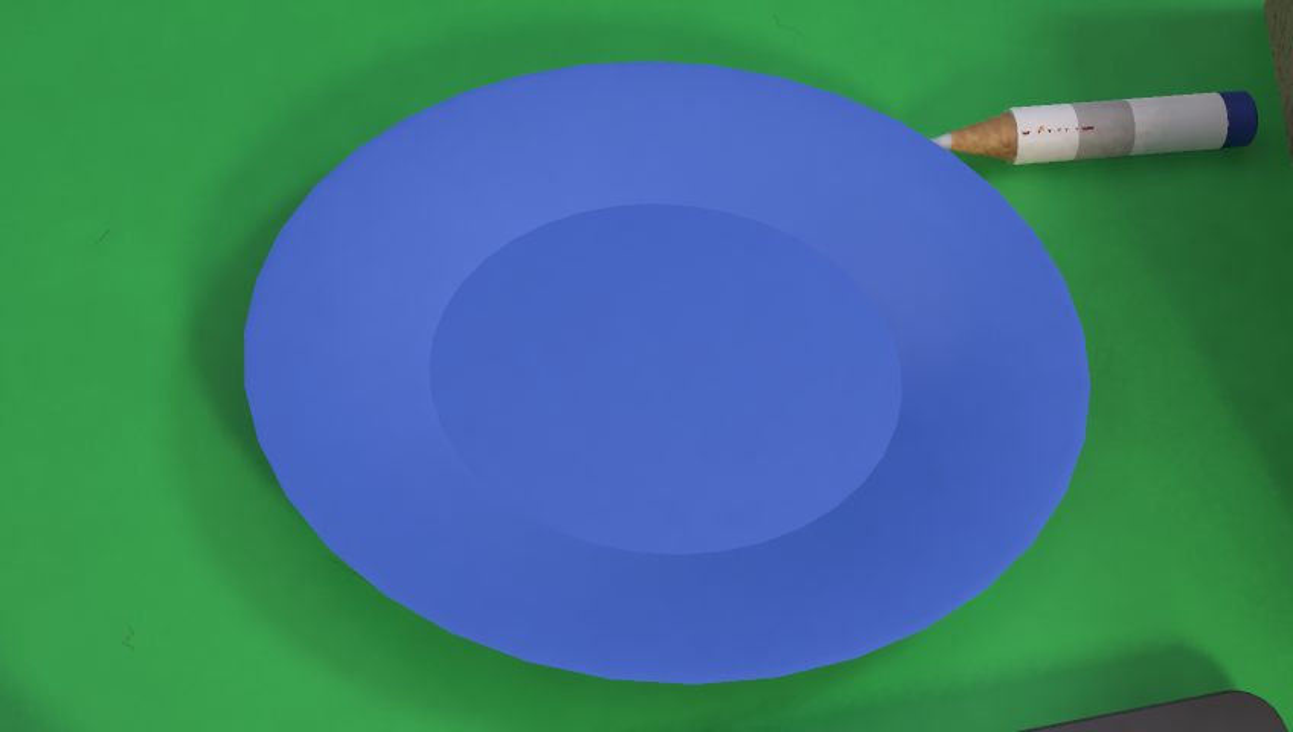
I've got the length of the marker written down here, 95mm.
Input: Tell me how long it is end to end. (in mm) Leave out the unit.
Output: 95
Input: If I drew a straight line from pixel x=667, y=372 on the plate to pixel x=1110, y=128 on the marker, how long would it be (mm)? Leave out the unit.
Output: 158
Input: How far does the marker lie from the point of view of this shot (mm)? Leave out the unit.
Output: 612
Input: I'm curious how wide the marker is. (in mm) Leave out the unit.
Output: 16
